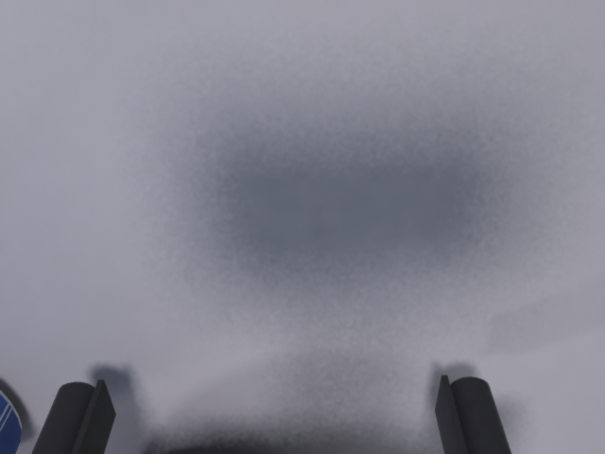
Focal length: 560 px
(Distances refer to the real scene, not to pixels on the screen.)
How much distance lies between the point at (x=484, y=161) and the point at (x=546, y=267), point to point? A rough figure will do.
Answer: around 0.04 m
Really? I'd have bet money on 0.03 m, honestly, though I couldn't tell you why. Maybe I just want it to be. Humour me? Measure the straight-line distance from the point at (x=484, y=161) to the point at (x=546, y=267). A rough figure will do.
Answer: around 0.04 m
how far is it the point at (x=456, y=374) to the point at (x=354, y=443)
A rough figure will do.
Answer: around 0.04 m
